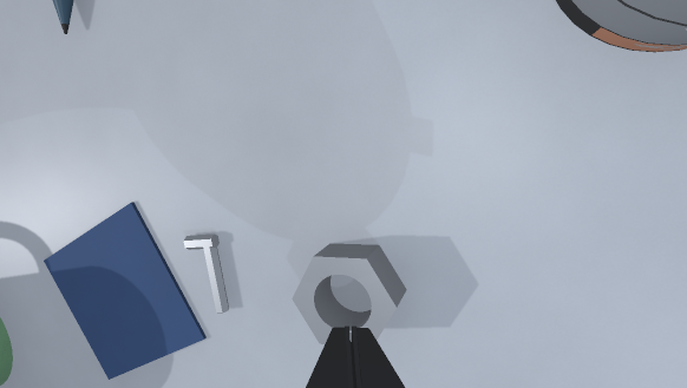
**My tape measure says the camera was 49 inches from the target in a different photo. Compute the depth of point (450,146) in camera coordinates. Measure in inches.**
Approximately 7.5 inches.

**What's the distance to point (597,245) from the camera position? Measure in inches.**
Looks like 7.1 inches.

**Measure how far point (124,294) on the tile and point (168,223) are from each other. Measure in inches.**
2.1 inches

